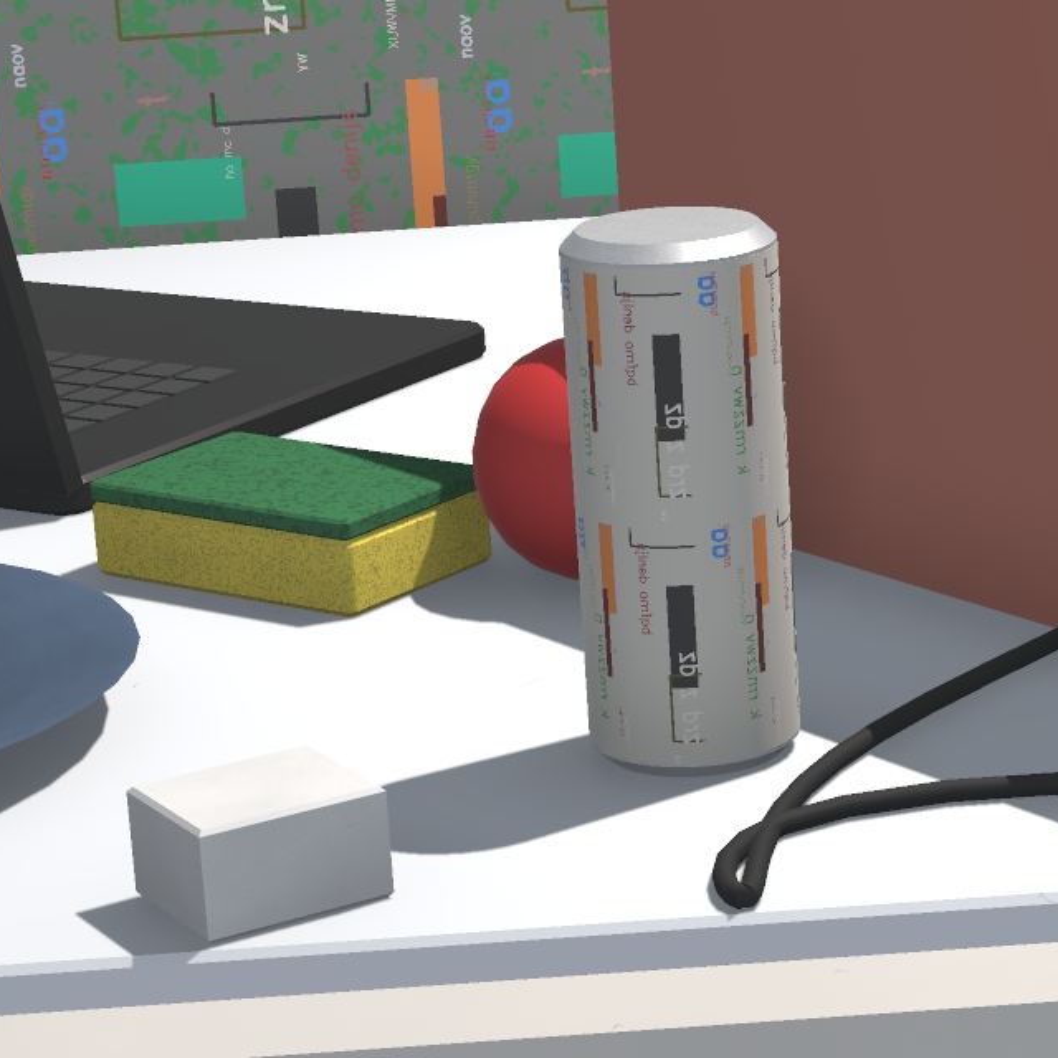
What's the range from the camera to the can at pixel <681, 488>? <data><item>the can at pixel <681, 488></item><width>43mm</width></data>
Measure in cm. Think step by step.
True span ≈ 4.3 cm, as given
Edges: (574, 496), (787, 486)
Span in pixels = √((787 − 574)² + (496 − 486)²) = 213 px
Focal length ≈ 3860 px
Depth = focal length × true span / span in pixels = 3860 × 4.3 / 213 = 77.9 cm
